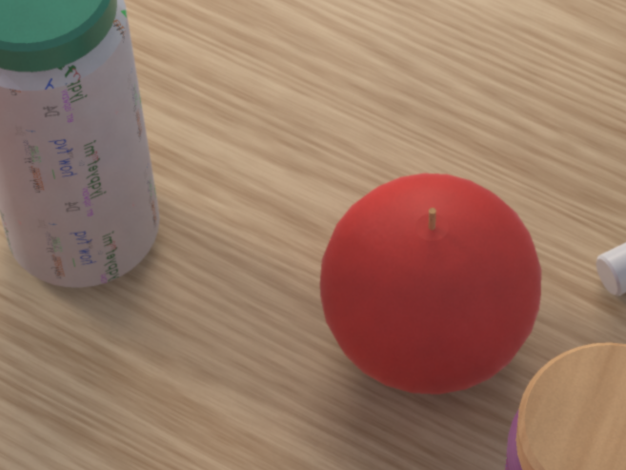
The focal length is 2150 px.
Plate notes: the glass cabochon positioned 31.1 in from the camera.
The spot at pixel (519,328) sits 30.1 in from the camera.
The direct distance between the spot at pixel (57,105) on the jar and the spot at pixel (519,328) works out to 7.1 in.
